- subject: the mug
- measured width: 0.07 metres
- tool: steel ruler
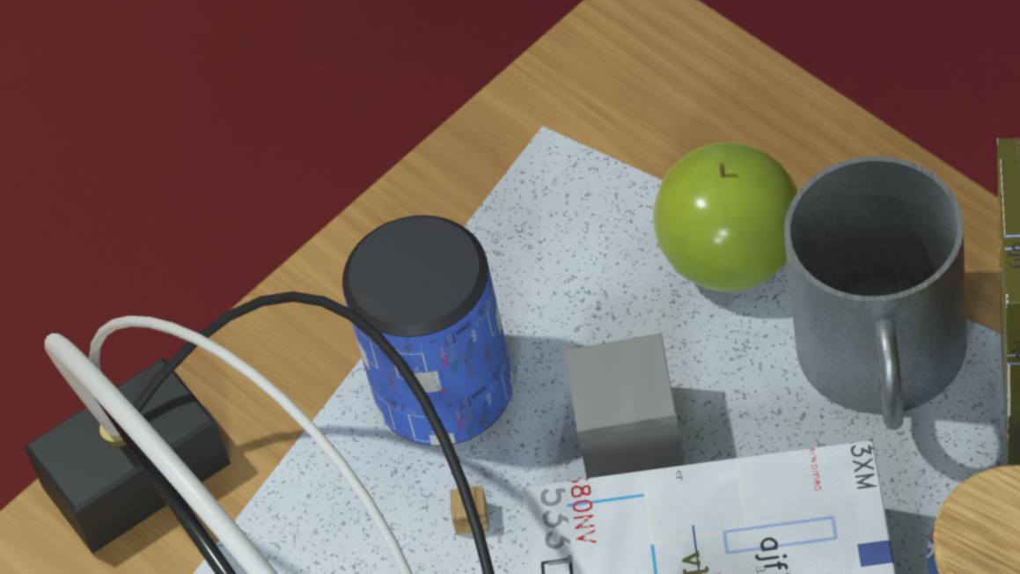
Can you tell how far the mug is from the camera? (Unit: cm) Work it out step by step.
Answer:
True span = 7.0 cm, as given
Edge pixels: (790, 296), (965, 290)
Span in pixels = sqrt((965 - 790)^2 + (296 - 290)^2) = 175 px
Focal length: about 3410 px
Distance = focal length * true span / span in pixels = 3410 * 7.0 / 175 = 136.4 cm
